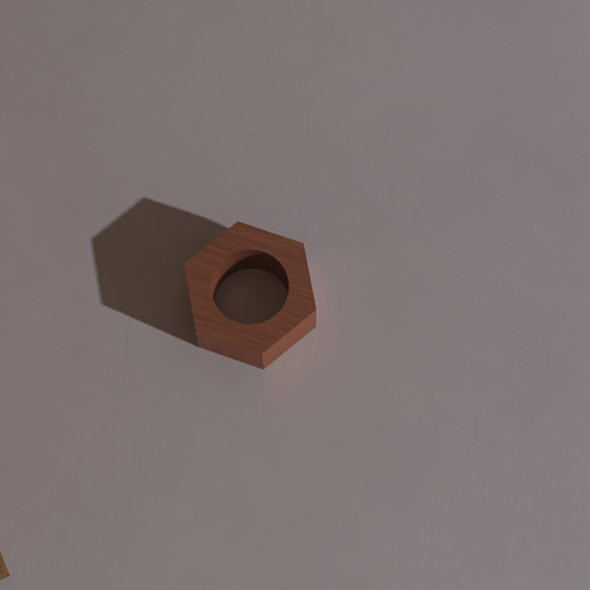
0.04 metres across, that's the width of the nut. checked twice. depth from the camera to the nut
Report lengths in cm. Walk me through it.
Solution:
Physical size = 4.0 cm (from the question)
Edge pixels: (192, 306), (310, 284)
Apparent size = √((310 − 192)² + (306 − 284)²) = 120 px
Focal length ≈ 2020 px
Distance from the camera = focal length × physical size ÷ apparent size = 2020 × 4.0 ÷ 120 = 67.3 cm
